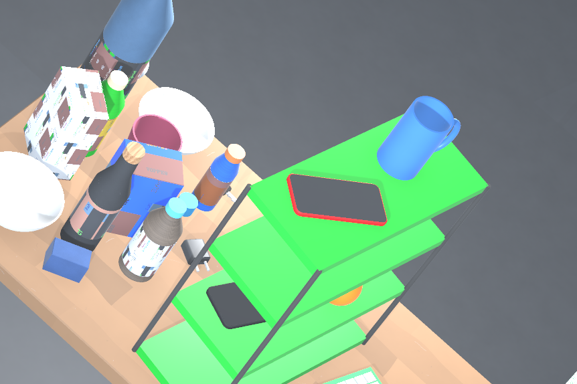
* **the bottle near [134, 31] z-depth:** 466 centimetres
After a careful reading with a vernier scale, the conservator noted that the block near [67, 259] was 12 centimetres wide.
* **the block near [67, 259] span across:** 12 centimetres
